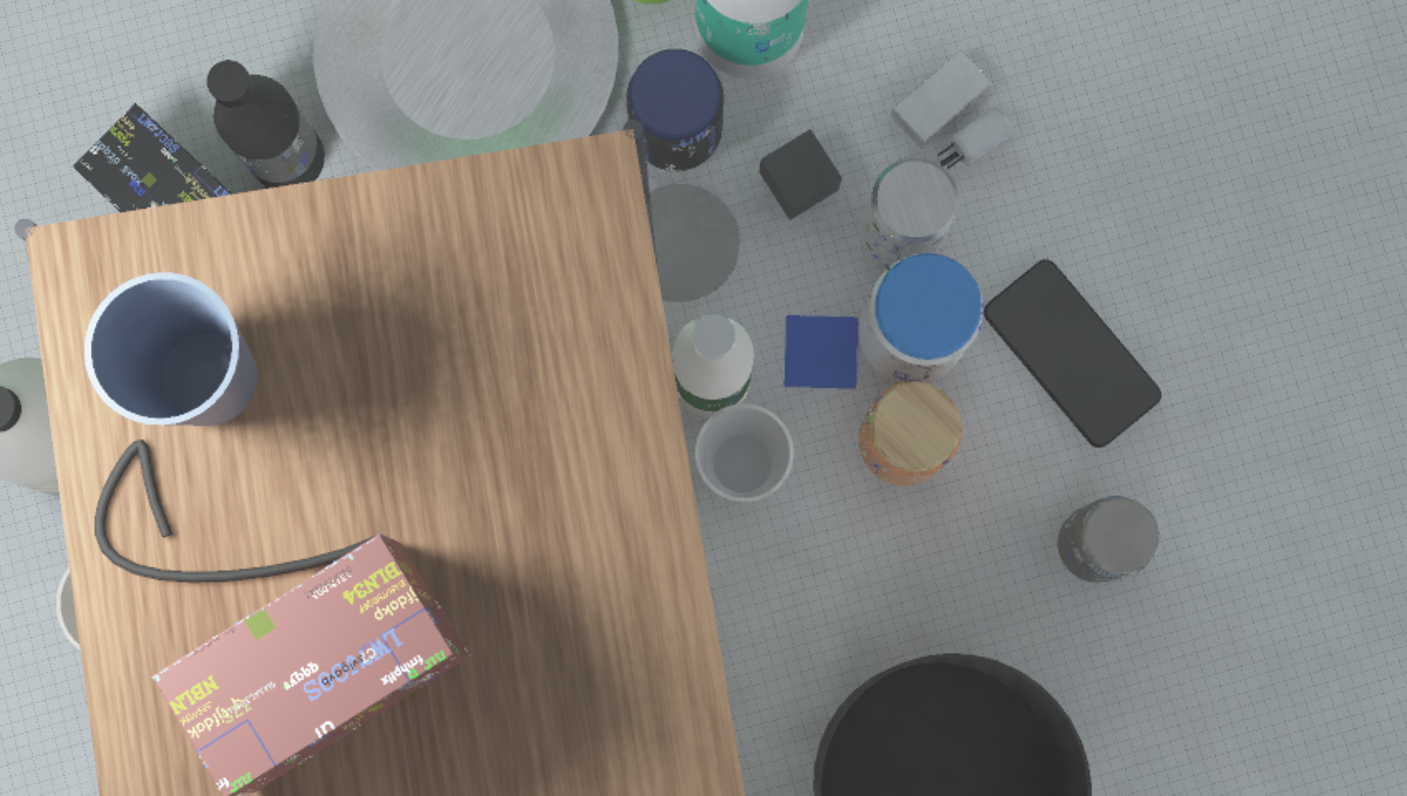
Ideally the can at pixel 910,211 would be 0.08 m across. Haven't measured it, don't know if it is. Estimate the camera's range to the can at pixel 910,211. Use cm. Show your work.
Physical span ≈ 6.2 cm
Edge pixels: (872, 196), (946, 233)
Span in the image = √((946 - 872)² + (233 - 196)²) = 83 px
Focal length ≈ 2250 px
Depth = focal length · physical span / span in the image = 2250 · 6.2 / 83 = 168.1 cm
